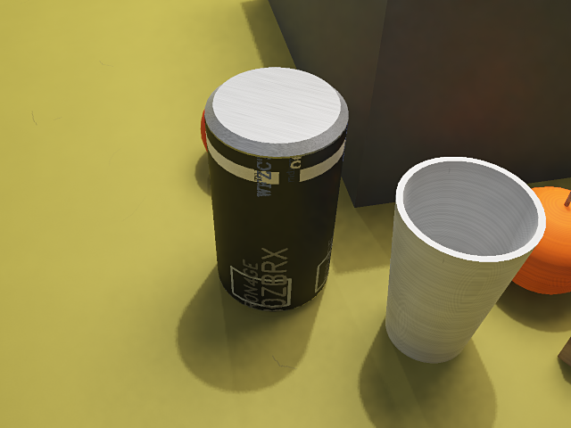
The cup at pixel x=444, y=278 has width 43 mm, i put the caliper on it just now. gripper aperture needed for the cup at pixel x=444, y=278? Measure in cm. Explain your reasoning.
True size = 4.3 cm (from the question)
So the width is 4.3 cm.
